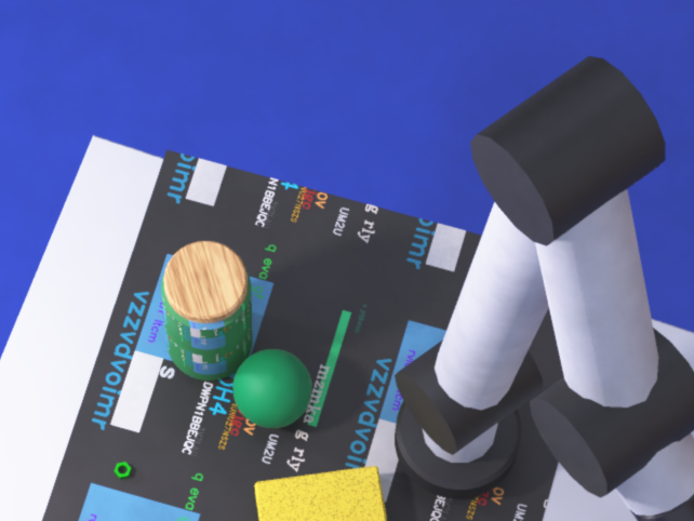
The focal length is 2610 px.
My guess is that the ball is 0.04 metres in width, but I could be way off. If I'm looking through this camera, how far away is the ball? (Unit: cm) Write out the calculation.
True size: about 6.7 cm
Edge pixels: (234, 388), (311, 388)
Size in pixels = 311 - 234 = 77 px
Distance from the camera = focal length * true size / size in pixels = 2610 * 6.7 / 77 = 227.1 cm
